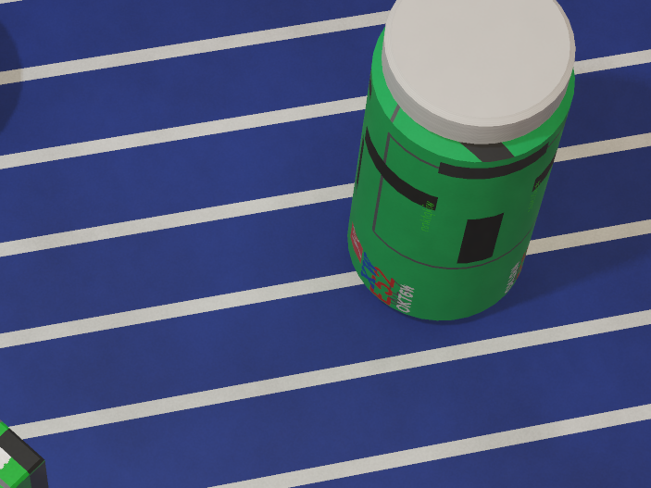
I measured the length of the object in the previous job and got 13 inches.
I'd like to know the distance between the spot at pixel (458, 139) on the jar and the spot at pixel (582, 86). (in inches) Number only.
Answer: 7
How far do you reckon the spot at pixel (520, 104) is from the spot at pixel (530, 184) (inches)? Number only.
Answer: 1.9
